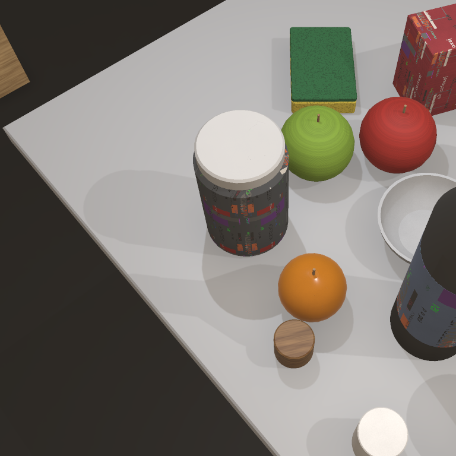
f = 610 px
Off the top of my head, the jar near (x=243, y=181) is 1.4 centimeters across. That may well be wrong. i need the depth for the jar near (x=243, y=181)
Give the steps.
Physical size ~ 7.9 cm
Opposite edges: (197, 183), (288, 183)
Apparent size = 288 - 197 = 91 px
Depth = focal length * physical size / apparent size = 610 * 7.9 / 91 = 53.0 cm
